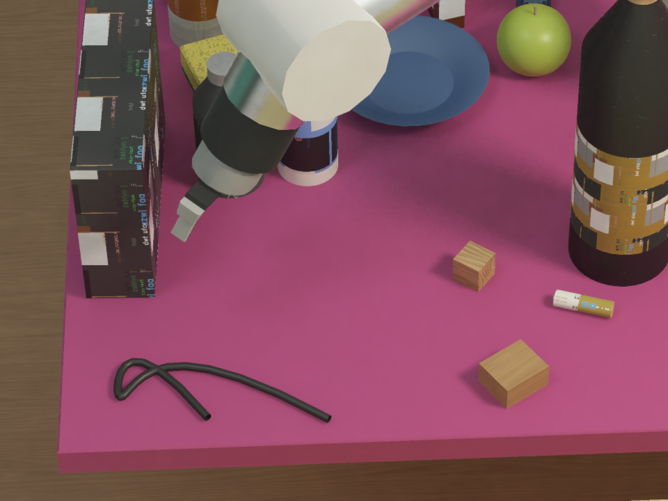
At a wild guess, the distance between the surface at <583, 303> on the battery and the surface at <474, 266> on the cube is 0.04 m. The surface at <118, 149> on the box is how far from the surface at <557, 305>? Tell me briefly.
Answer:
About 0.39 m.
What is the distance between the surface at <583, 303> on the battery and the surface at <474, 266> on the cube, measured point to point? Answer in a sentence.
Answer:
The distance is about 0.1 m.
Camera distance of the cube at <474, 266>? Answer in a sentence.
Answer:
It's about 2.27 m away.
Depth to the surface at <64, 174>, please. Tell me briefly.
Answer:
About 3.61 m from the camera.
